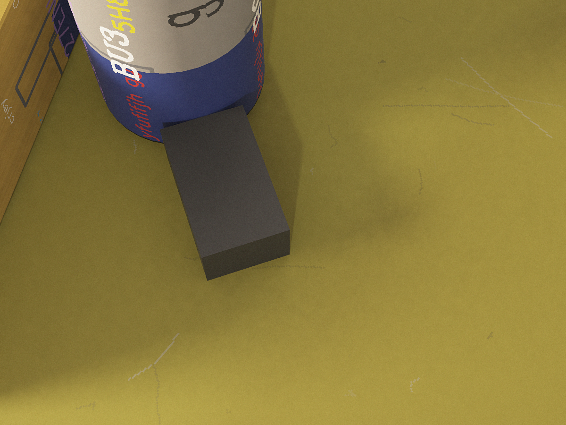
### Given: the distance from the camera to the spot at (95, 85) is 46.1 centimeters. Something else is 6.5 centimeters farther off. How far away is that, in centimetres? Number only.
52.6

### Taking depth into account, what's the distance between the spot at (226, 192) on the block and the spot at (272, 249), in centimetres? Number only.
3.5

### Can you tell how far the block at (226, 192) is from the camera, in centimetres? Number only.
40

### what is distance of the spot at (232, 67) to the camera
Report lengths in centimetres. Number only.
39.8

